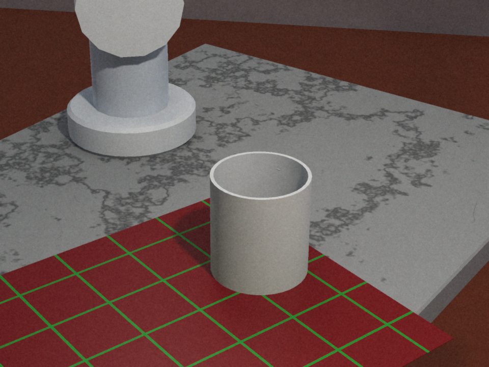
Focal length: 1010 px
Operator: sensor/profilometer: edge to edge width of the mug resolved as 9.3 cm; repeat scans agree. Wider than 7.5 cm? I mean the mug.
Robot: yep
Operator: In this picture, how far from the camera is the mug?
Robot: approx. 91.8 cm
